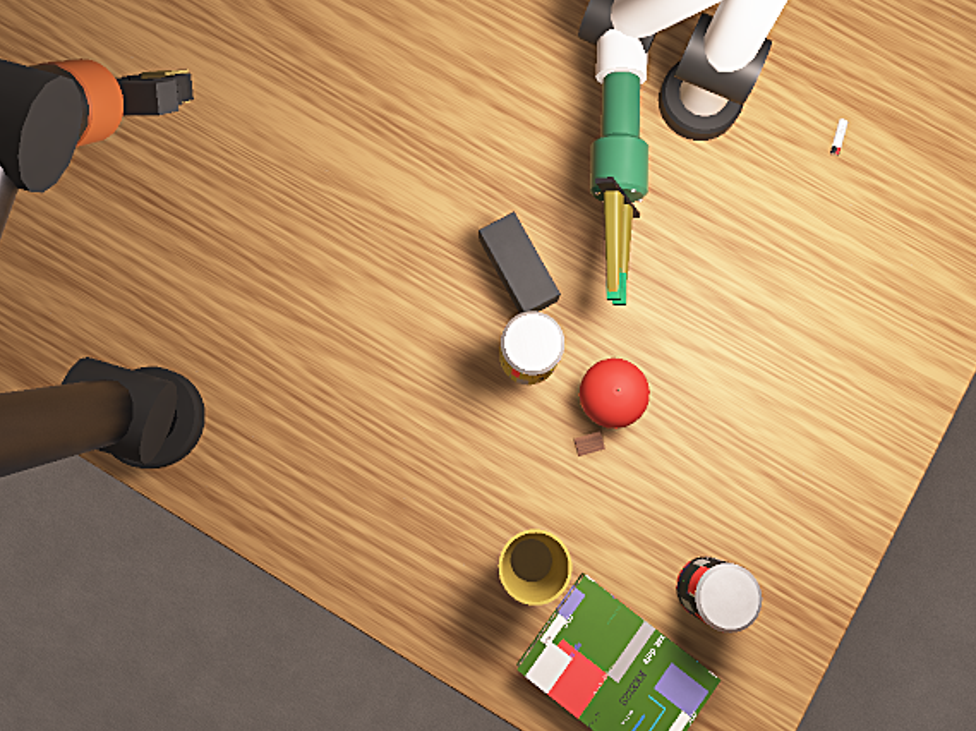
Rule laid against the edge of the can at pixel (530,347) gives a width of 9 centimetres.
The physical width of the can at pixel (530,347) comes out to 9 centimetres.
